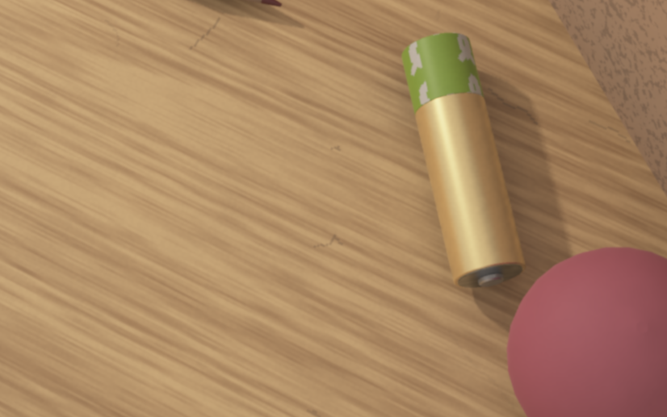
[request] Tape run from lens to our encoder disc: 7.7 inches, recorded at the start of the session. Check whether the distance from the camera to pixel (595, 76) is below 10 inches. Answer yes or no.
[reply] no
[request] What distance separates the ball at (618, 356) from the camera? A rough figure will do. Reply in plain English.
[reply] About 10 inches.
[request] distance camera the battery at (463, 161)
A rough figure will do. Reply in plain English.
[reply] That's 12 inches.
